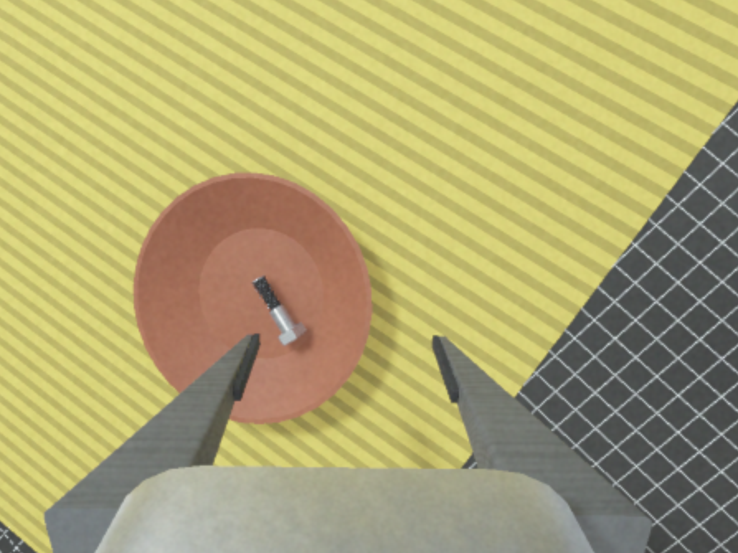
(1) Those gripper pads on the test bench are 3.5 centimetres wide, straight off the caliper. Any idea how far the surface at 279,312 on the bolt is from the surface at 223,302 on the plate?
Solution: The distance is about 4.3 centimetres.
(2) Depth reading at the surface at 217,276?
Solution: It's roughly 27.7 centimetres from the lens.
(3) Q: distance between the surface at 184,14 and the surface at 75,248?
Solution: Roughly 16.8 centimetres.
